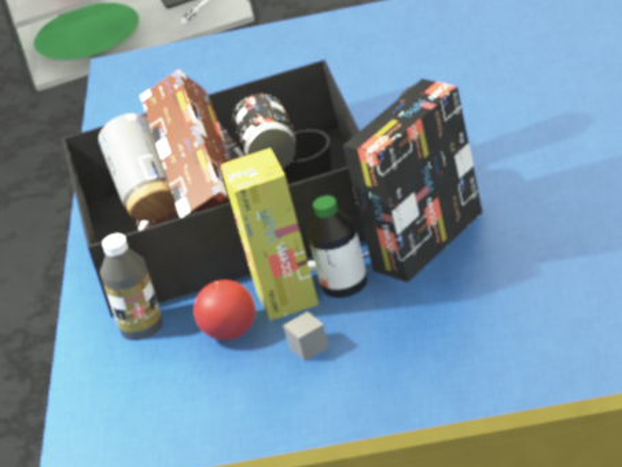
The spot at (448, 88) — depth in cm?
268 cm, roughly.
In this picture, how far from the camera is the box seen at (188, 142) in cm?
I'd estimate 279 cm.
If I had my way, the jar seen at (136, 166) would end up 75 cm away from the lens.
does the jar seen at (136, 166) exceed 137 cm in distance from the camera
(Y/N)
Y
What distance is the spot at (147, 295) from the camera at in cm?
270 cm or so.
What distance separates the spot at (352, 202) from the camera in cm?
Around 277 cm.
